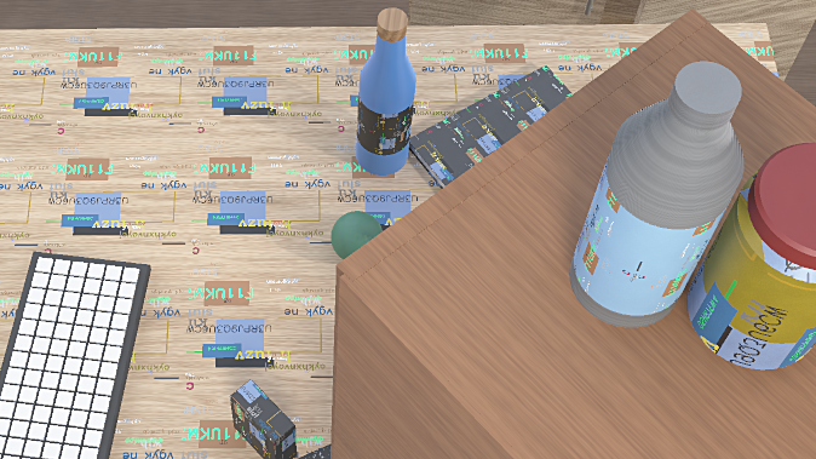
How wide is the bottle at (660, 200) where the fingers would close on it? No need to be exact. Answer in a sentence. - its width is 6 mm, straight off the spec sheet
It looks closer to 6 cm, so I'd double-check that 6 mm.
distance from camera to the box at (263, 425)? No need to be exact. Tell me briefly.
Estimated at 121 cm.
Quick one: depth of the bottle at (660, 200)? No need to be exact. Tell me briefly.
61 cm or so.
